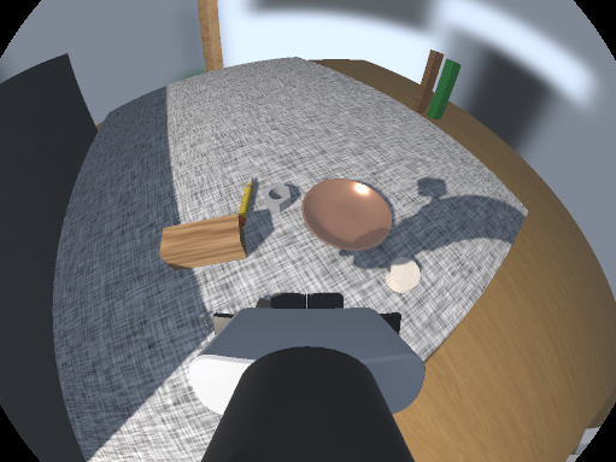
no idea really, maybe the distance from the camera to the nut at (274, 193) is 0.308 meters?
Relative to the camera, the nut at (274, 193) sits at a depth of 0.341 meters.
